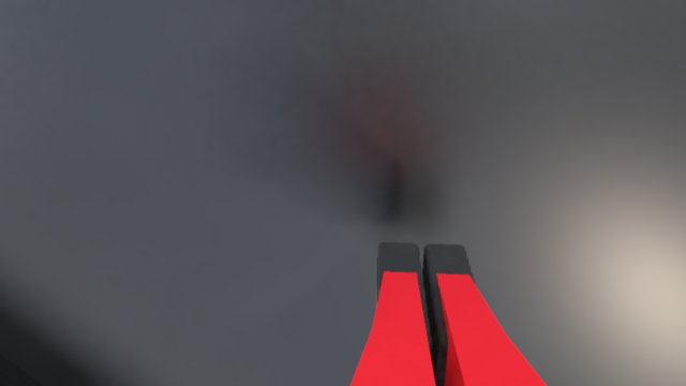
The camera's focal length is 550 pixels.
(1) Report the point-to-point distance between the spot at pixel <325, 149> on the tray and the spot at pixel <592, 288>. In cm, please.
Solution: 7 cm.
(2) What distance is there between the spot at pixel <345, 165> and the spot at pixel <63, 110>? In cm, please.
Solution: 5.8 cm.
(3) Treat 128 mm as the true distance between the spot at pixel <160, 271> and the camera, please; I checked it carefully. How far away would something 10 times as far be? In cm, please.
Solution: 128 cm.
